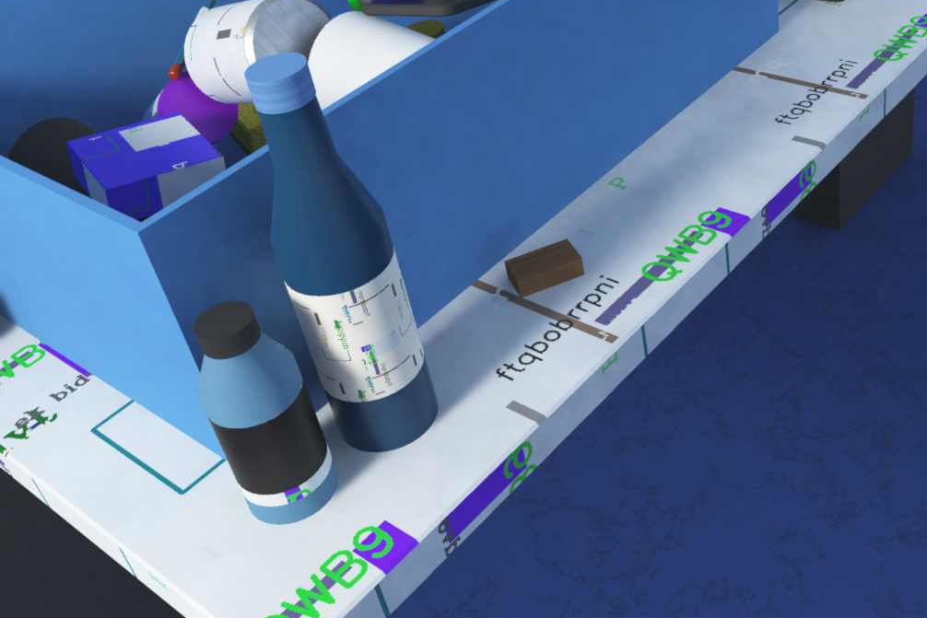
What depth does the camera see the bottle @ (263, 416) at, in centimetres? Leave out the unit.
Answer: 57.3
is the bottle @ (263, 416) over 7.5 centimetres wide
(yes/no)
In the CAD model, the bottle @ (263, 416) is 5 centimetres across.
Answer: no
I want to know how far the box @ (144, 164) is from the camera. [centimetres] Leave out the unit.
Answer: 77.4
